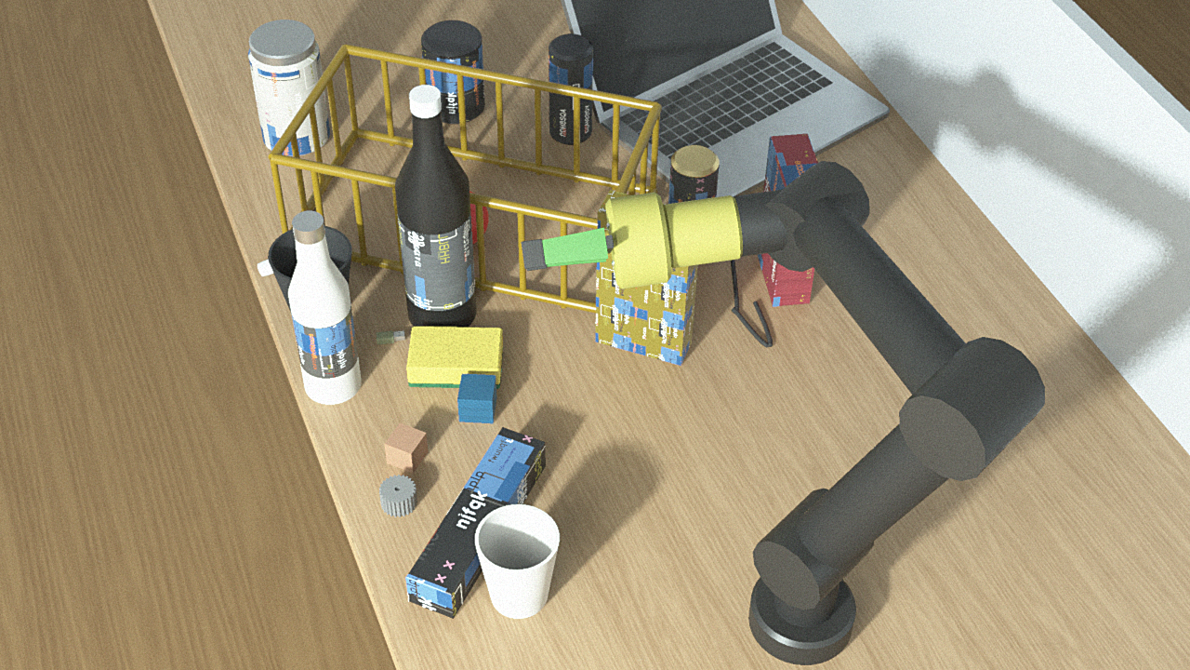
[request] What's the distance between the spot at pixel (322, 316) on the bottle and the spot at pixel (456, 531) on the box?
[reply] Around 0.26m
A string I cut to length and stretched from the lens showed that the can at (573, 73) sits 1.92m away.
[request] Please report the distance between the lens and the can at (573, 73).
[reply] 1.92m
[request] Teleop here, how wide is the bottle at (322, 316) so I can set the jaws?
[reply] Around 0.06m
